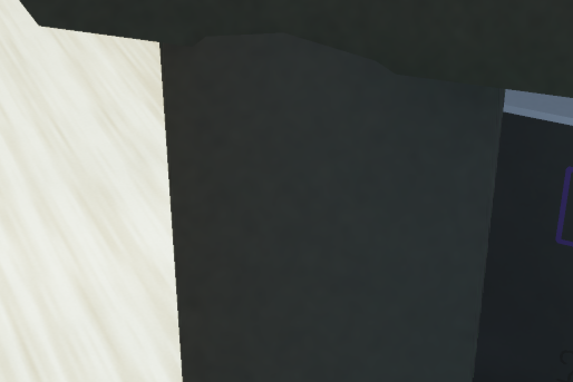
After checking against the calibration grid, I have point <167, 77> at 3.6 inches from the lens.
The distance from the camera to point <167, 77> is 3.6 inches.
